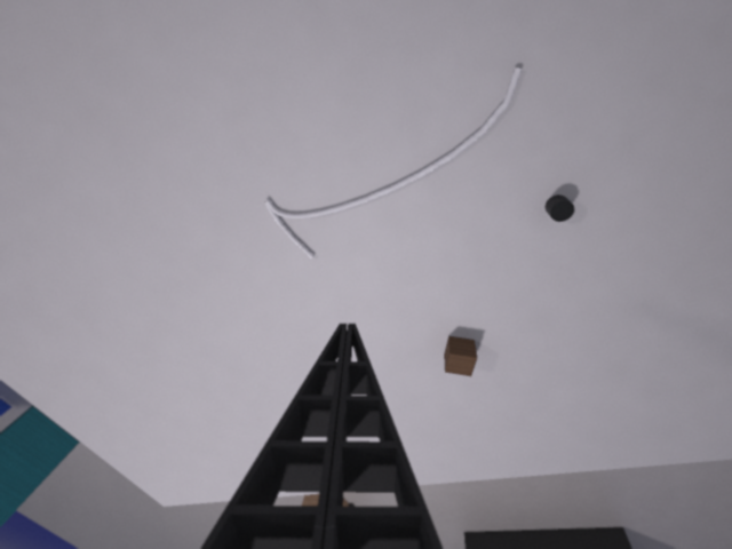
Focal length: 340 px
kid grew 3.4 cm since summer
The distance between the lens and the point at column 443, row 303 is 46 cm.
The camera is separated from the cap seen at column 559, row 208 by 35 cm.
